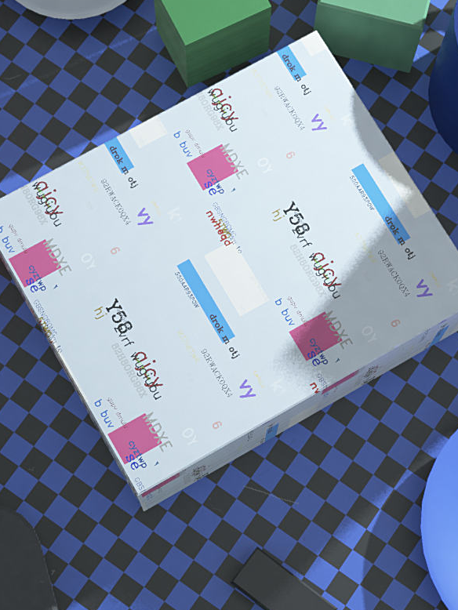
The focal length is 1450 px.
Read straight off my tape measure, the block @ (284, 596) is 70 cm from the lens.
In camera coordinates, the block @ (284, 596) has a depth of 70 cm.
